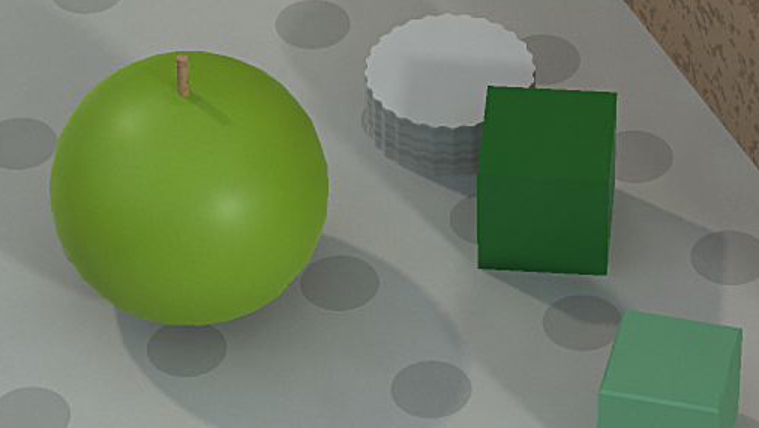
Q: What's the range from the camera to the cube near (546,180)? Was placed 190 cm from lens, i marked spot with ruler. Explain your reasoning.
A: Distance from the camera = 190.0 cm (given)
There's nothing to calculate: the depth is 190.0 cm.
